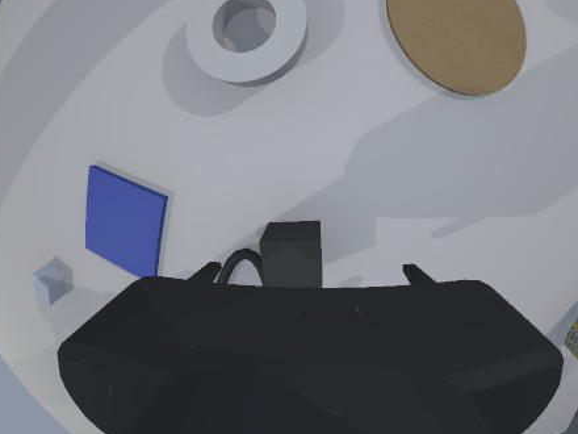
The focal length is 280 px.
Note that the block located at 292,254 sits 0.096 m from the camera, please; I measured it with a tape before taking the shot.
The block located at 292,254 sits 0.096 m from the camera.
